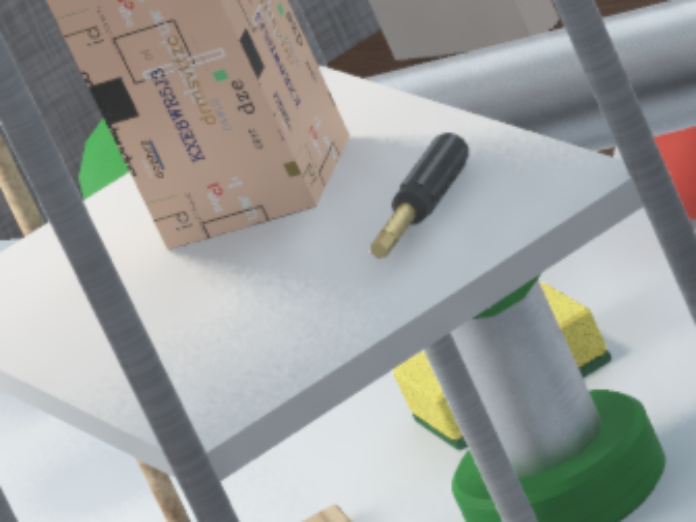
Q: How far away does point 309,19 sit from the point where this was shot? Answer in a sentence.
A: It's about 5.4 m away.
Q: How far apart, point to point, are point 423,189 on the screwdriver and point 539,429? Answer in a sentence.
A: The distance is about 0.4 m.
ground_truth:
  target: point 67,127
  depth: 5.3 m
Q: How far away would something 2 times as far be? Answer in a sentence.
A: Going by the figure you gave, it's 10.6 m.
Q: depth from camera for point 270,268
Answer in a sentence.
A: The camera is 2.11 m from point 270,268.
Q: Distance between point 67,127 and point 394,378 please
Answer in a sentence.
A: I get 2.6 m.
